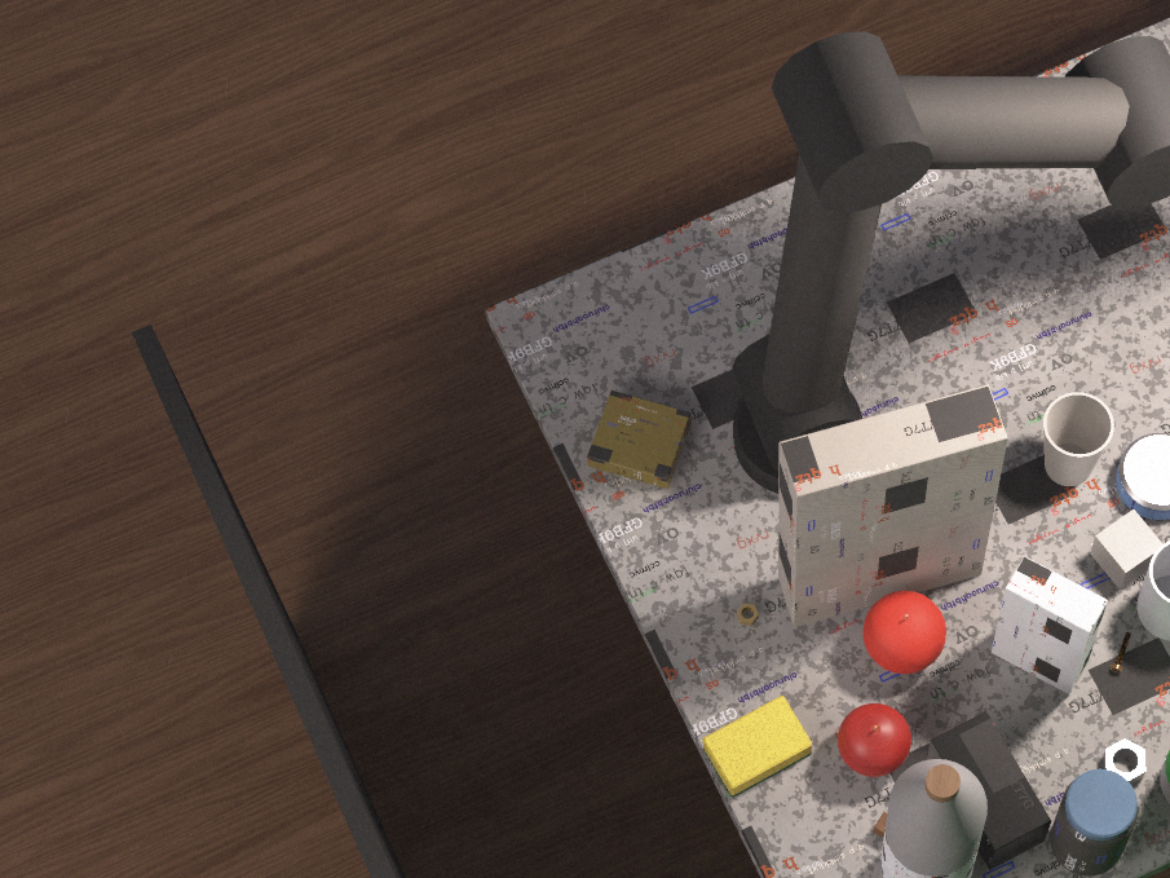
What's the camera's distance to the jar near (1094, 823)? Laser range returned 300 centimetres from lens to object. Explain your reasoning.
Depth ≈ 300.0 cm (your figure)
So the depth is 300.0 cm.
